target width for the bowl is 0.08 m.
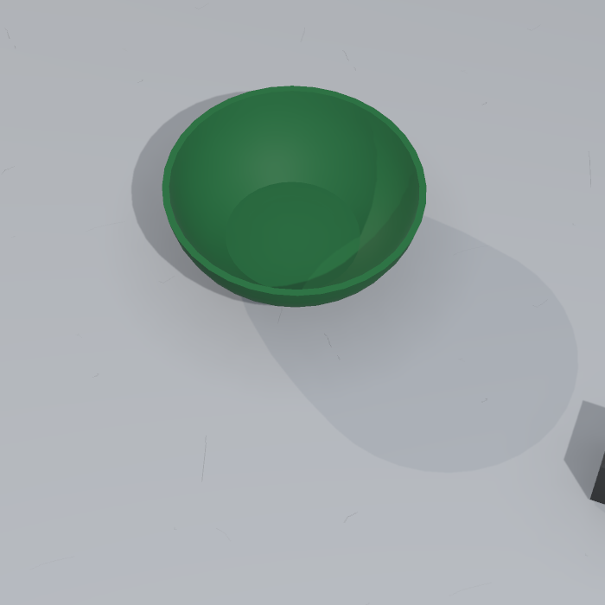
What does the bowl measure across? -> 0.111 m
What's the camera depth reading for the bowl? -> 0.795 m
